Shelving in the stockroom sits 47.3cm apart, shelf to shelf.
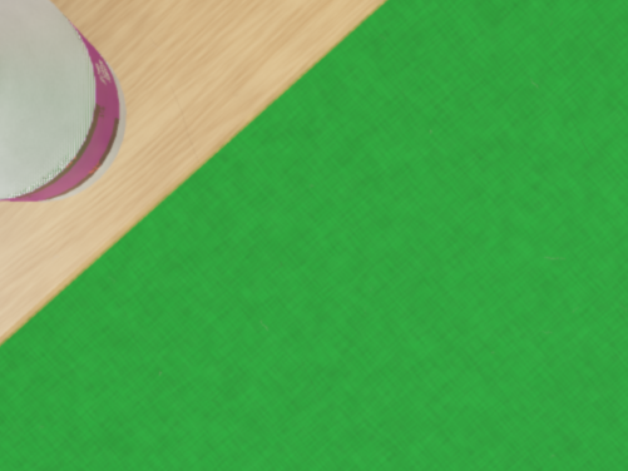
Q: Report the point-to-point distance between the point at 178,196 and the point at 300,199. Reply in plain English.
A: Measured point to point, the point at 178,196 and the point at 300,199 are 12.1cm apart.
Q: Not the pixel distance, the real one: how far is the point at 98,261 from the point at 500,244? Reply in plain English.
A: Taking depth into account, the point at 98,261 and the point at 500,244 are 40.2cm apart.
